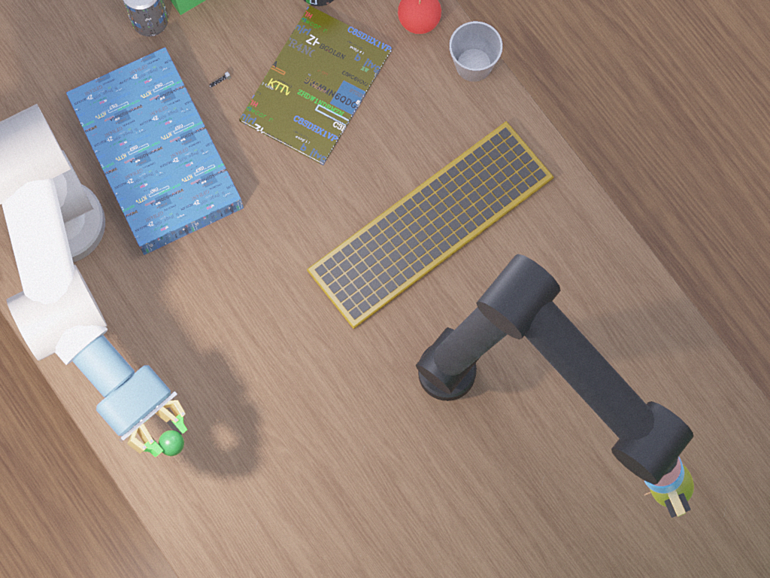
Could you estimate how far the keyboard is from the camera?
About 2.89 m.
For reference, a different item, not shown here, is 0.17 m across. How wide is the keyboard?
About 0.13 m across.
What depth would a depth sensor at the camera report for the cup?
I'd say 2.99 m.
